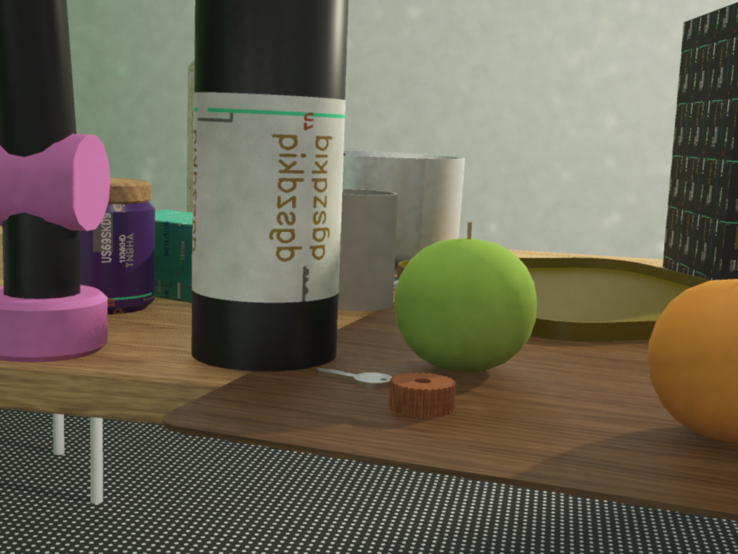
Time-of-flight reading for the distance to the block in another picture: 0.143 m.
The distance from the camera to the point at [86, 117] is 4.644 m.
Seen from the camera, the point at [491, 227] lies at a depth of 4.234 m.
